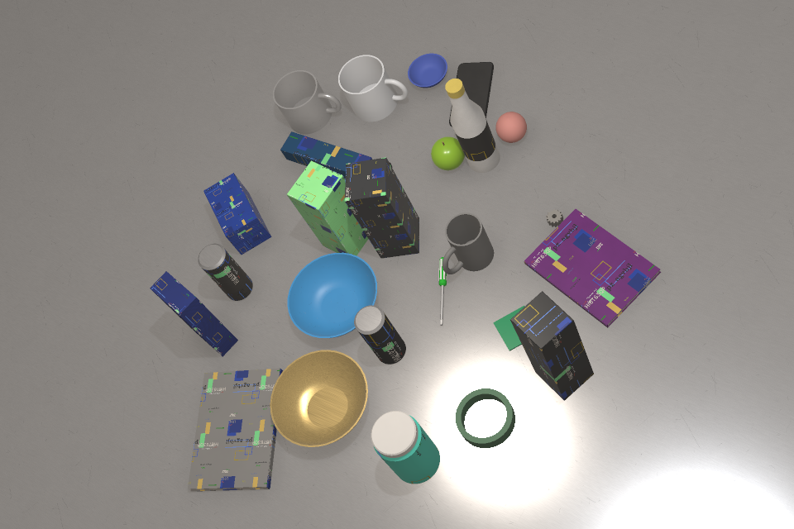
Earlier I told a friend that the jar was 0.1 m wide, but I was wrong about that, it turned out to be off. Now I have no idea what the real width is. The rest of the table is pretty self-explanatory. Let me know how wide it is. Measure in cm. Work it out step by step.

Depth ≈ 182.4 cm
Edge pixels: (387, 463), (424, 430)
Size in the image = √((424 − 387)² + (463 − 430)²) = 50 px
Focal length ≈ 1180 px
Physical size = depth × size in the image ÷ focal length = 182.4 × 50 ÷ 1180 = 7.7 cm
